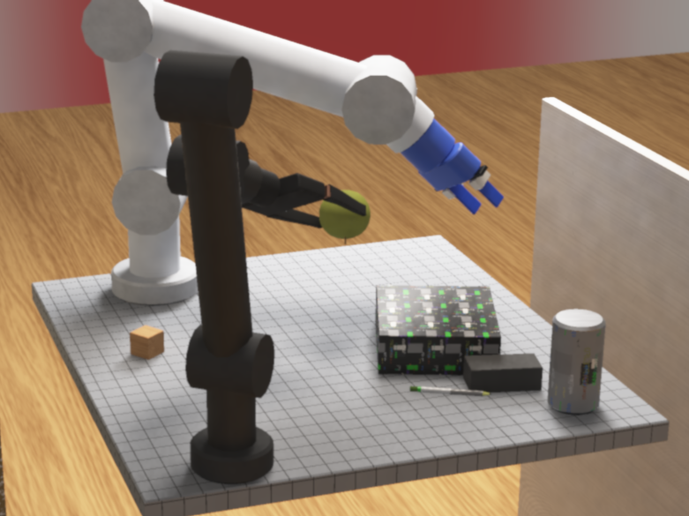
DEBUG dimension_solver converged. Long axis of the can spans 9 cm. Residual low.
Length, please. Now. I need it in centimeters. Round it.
9 cm
